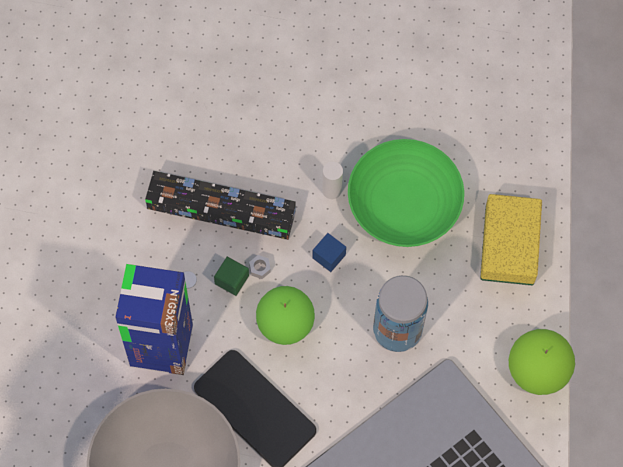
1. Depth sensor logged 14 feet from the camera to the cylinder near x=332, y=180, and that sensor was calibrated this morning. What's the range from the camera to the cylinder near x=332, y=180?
14 feet
